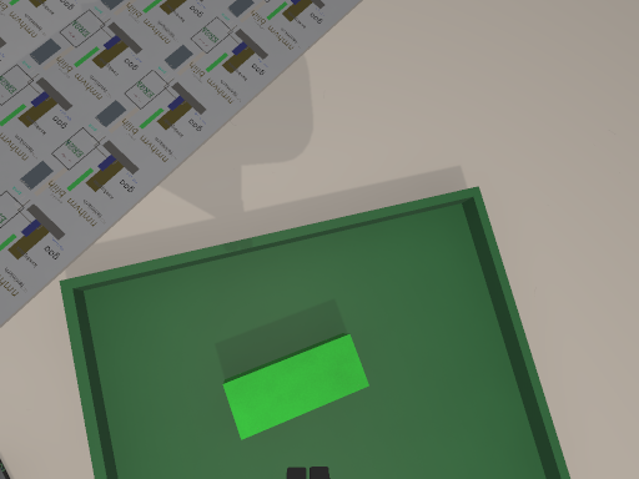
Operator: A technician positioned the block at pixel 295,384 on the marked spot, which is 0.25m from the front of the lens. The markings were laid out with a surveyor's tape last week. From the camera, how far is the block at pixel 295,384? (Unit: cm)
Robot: 25 centimeters
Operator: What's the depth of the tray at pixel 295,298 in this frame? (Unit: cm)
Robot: 28 centimeters
